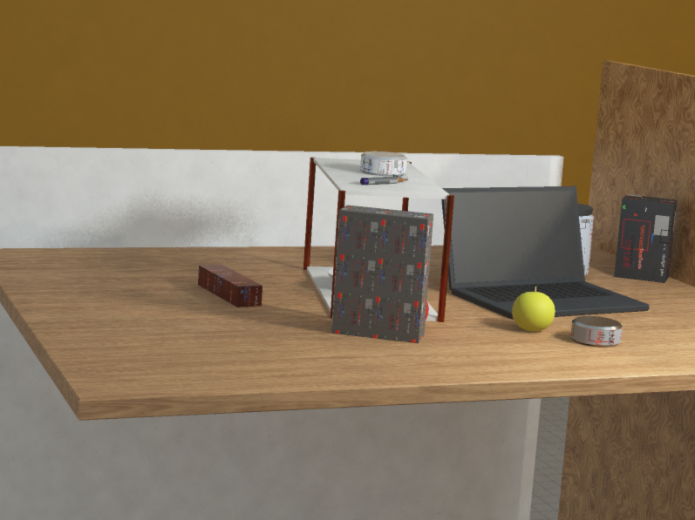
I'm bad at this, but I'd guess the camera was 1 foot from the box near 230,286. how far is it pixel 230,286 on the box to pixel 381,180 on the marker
About 1.1 feet
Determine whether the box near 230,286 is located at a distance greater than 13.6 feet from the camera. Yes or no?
No
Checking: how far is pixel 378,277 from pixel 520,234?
About 1.8 feet
